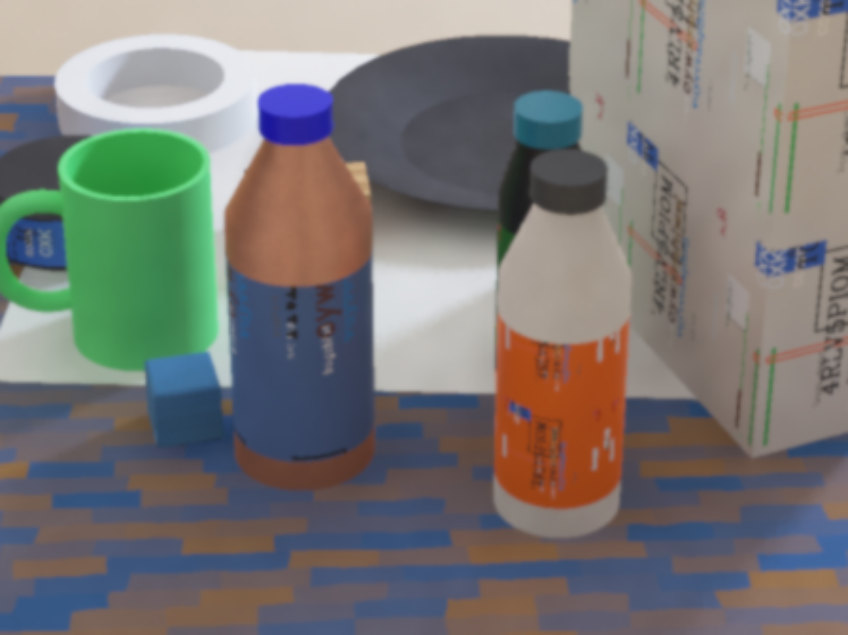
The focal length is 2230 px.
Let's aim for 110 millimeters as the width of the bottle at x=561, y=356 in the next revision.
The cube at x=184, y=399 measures 31 millimeters across.
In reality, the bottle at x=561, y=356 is 52 millimeters wide.
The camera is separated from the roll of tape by 1270 millimeters.
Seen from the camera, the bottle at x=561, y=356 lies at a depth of 882 millimeters.
